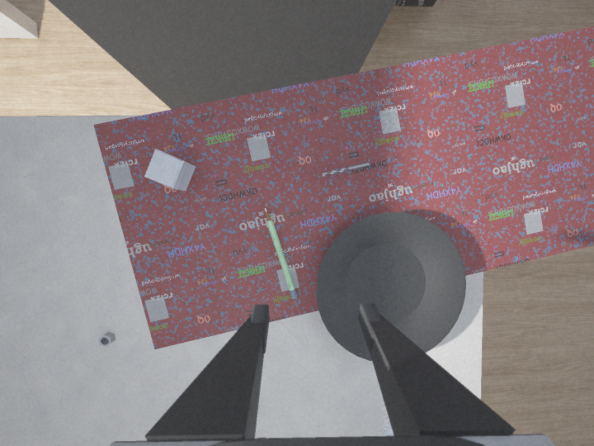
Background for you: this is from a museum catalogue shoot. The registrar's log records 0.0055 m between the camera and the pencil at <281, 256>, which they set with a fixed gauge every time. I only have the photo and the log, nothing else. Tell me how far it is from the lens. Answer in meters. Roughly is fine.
It looks closer to 0.25 m, so I'd double-check that 0.0055 m.
